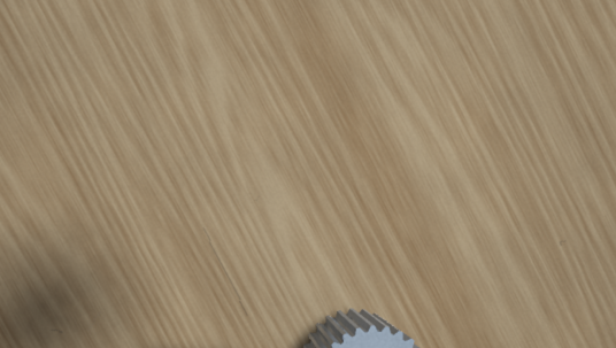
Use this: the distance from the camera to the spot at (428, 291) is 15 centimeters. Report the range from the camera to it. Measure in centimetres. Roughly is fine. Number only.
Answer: 15
